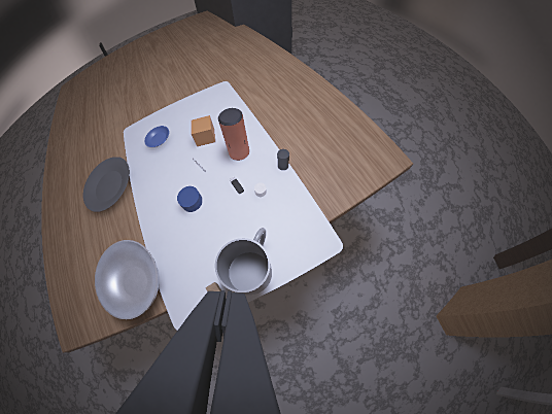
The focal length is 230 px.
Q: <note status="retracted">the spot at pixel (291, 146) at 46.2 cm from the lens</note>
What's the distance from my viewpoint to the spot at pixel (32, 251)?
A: 133.6 cm
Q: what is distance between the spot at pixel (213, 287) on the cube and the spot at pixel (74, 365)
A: 181.8 cm
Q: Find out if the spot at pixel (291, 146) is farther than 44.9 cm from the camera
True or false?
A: true
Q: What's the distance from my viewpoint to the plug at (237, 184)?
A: 52.7 cm
